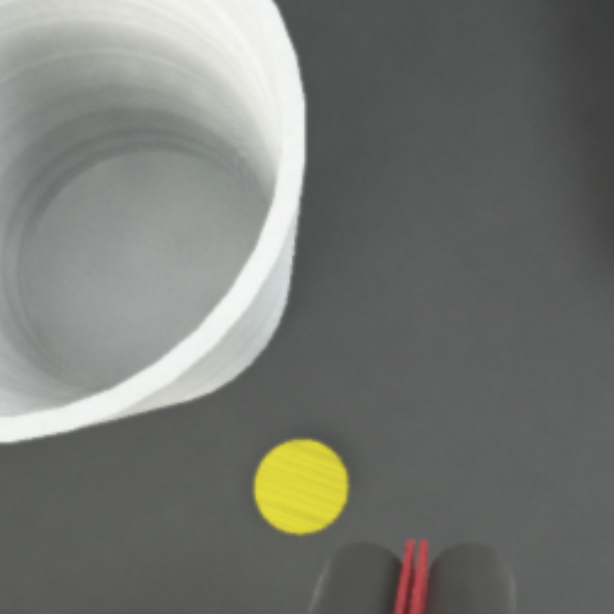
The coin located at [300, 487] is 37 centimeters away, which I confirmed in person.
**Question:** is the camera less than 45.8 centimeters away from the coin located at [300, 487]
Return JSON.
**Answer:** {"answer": true}

